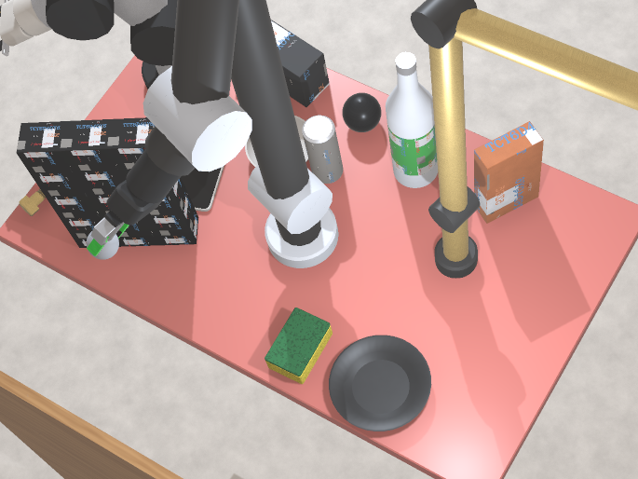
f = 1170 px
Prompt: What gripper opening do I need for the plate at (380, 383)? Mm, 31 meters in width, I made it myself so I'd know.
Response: That 31 meters doesn't fit this picture. I'd estimate 0.16 meters.

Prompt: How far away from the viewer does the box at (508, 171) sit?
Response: 1.8 meters.

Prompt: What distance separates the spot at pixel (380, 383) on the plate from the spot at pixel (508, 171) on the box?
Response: 0.38 meters.

